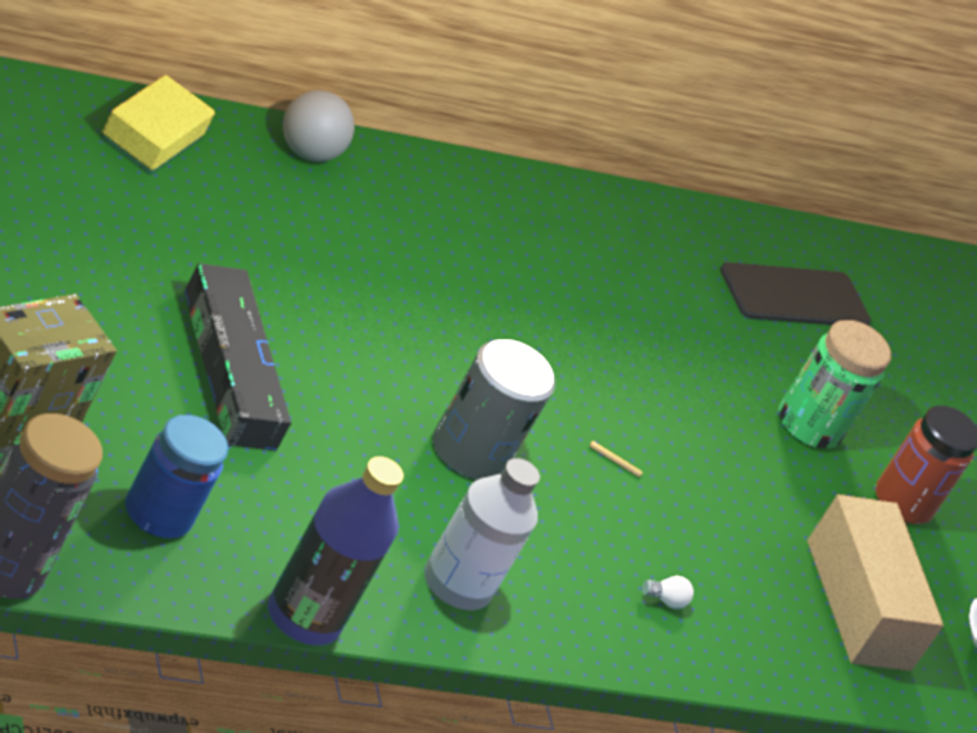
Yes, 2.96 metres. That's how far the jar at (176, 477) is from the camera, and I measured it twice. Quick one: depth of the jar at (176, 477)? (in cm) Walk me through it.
Distance ~ 296.0 cm, as given
So the depth is 296.0 cm.
